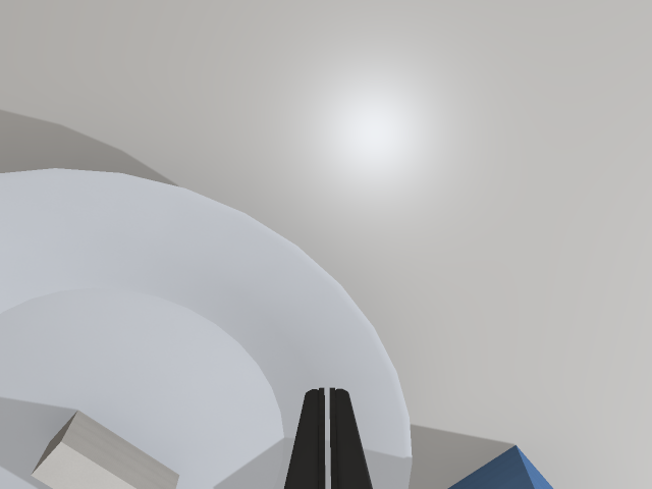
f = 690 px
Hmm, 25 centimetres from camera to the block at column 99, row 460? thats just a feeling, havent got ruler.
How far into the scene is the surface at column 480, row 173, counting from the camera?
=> About 25 centimetres.
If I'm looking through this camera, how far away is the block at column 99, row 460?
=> About 27 centimetres.
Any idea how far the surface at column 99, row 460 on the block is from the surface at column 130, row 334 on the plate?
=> About 5 centimetres.
